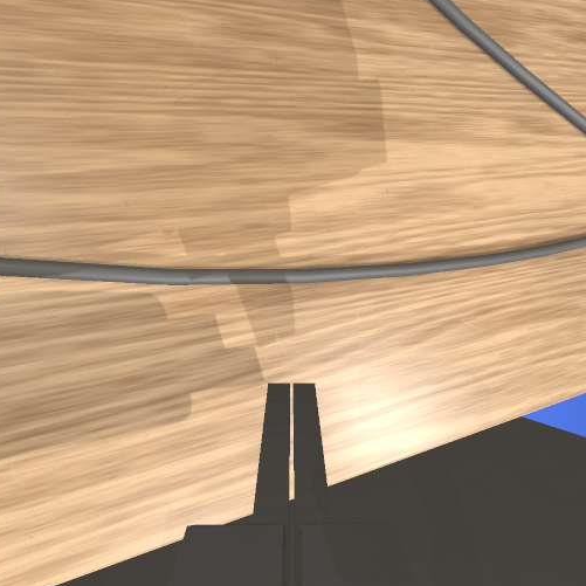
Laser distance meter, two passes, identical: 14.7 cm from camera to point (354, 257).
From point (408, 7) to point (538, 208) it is 12.8 cm.
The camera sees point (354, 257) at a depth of 14.7 cm.
